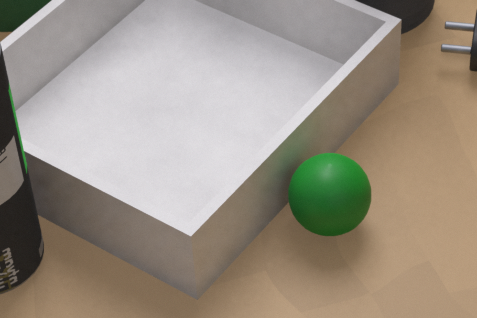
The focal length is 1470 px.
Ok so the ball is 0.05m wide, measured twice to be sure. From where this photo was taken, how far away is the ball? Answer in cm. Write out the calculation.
True size ≈ 5.0 cm (your figure)
Edges: (288, 194), (371, 194)
Apparent size = 371 - 288 = 83 px
Distance from the camera = focal length * true size / apparent size = 1470 * 5.0 / 83 = 88.6 cm
